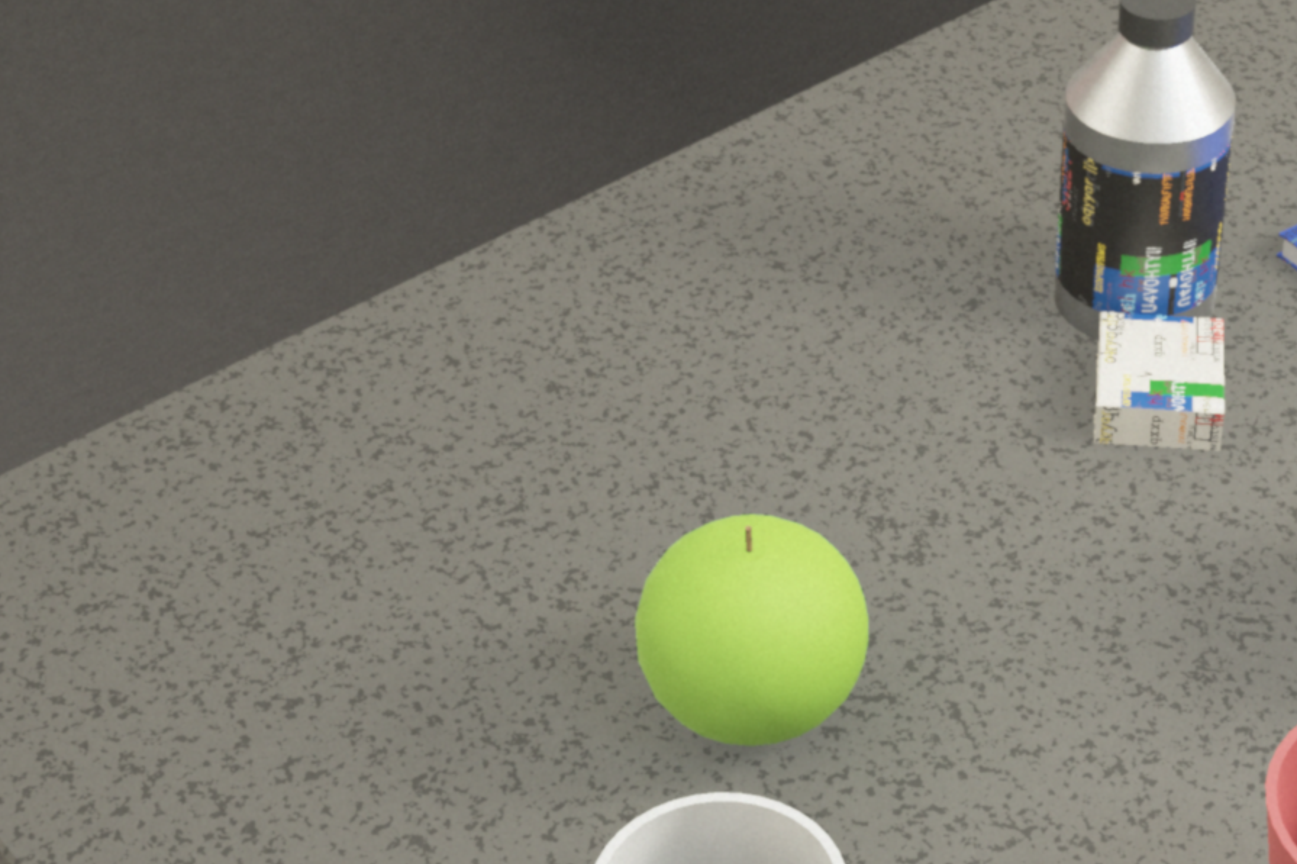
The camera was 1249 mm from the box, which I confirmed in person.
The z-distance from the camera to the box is 1249 mm.
